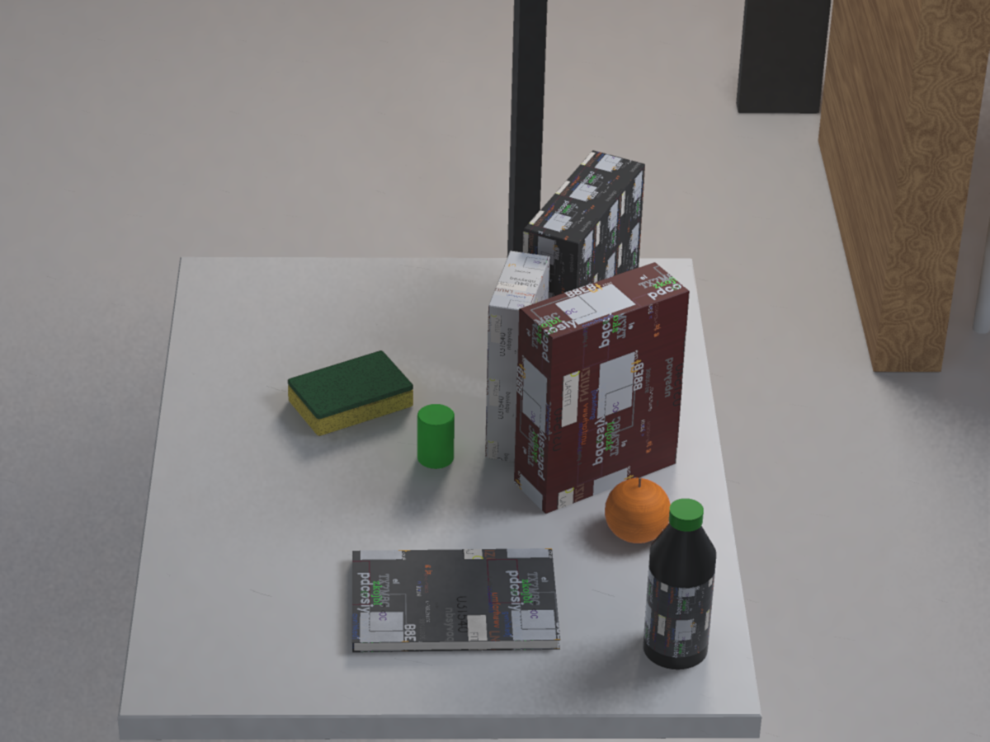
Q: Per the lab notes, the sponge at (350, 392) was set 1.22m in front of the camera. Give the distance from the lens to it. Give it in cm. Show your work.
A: Depth ~ 122.0 cm (given)
There's nothing to calculate: the depth is 122.0 cm.
